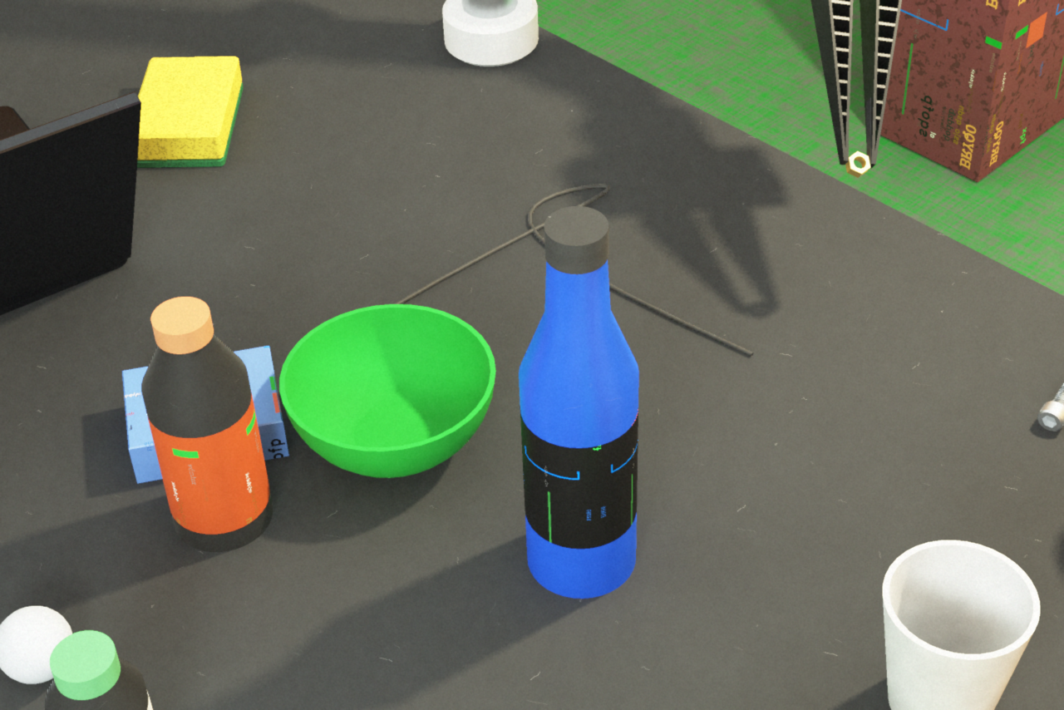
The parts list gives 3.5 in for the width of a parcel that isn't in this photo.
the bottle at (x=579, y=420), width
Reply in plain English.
The width across the bottle at (x=579, y=420) works out to 2.3 in.
